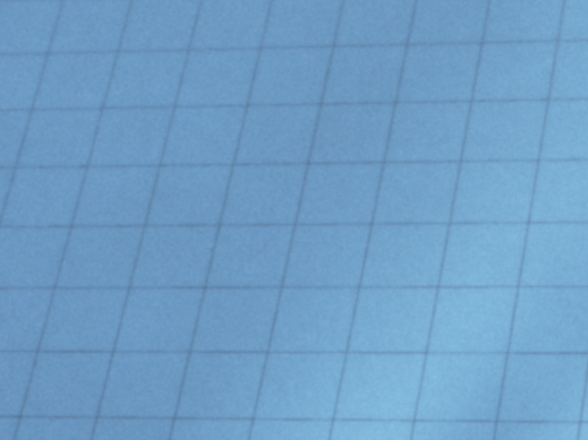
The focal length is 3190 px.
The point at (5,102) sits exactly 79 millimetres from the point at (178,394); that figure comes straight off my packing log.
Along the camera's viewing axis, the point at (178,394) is 524 millimetres out.
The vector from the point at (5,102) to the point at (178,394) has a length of 79 millimetres.
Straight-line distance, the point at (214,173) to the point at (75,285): 32 millimetres.
